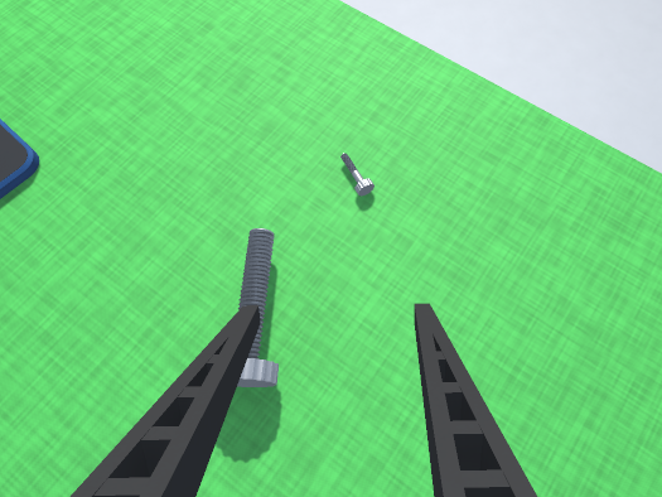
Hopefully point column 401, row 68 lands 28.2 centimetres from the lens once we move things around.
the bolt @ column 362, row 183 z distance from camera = 25.5 centimetres.
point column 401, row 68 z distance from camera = 29.3 centimetres.
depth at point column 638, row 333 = 22.2 centimetres.
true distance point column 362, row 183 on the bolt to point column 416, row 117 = 5.7 centimetres.
